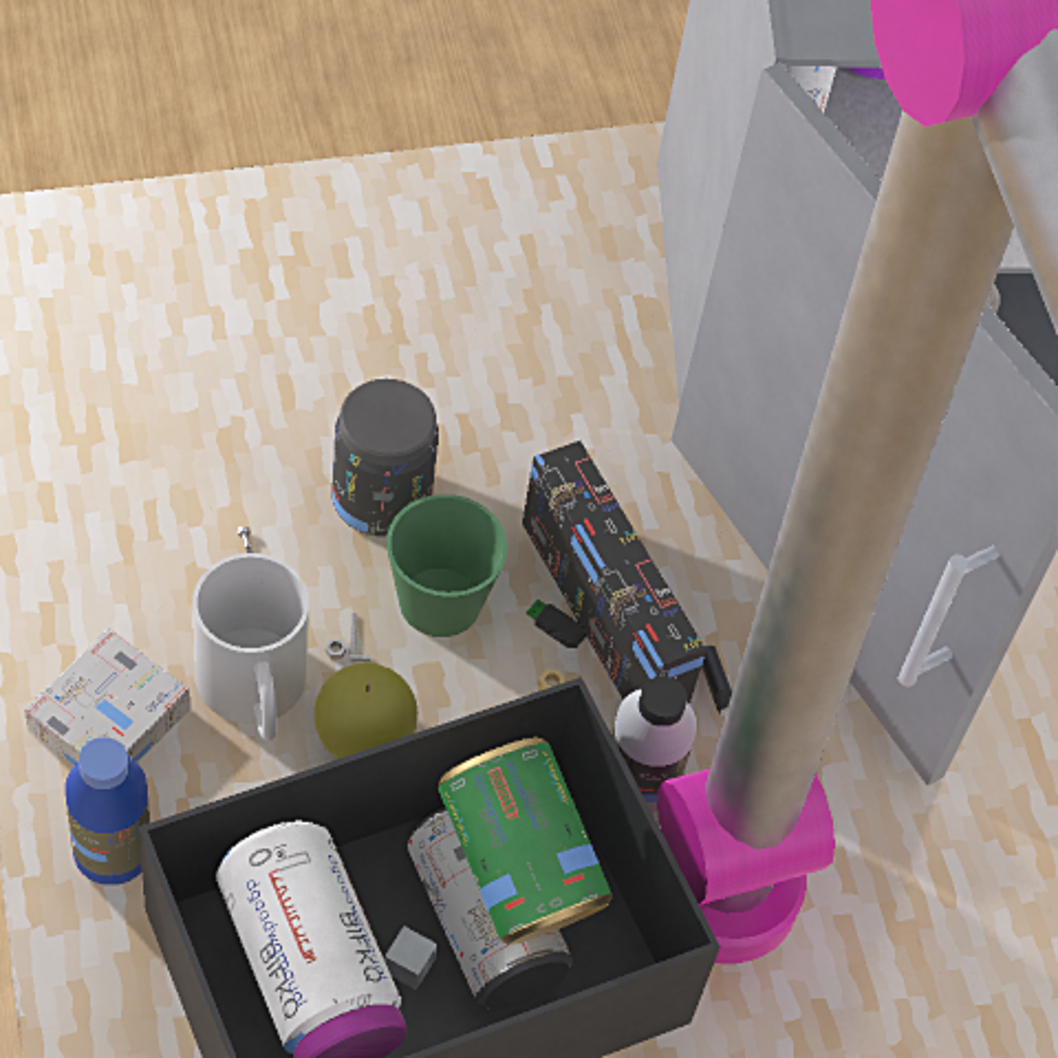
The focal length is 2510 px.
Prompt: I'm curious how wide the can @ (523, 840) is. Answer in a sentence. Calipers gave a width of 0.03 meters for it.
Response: No need to estimate: it's 0.03 meters.

